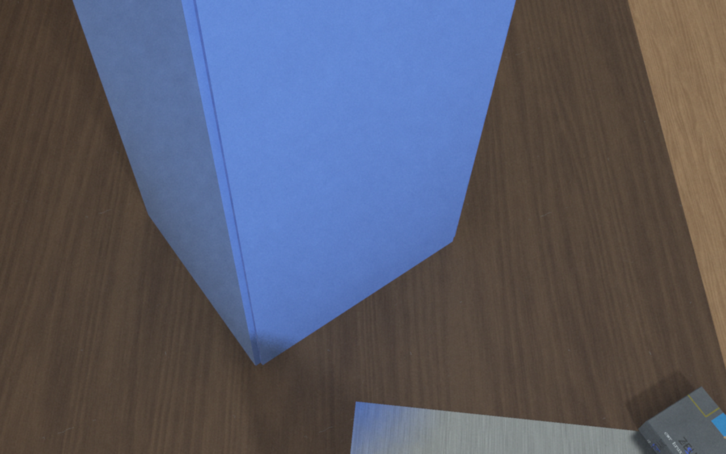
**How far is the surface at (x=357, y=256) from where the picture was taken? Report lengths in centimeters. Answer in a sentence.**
I'd estimate 76.9 centimeters.

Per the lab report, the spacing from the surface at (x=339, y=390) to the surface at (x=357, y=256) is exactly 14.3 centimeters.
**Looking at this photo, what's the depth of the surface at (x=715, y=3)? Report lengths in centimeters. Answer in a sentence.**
The camera is 240.1 centimeters from the surface at (x=715, y=3).

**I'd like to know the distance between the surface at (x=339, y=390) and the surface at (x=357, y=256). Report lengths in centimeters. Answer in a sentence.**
I get 14.3 centimeters.

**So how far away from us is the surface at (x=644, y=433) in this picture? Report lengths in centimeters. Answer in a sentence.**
The depth is 79 centimeters.

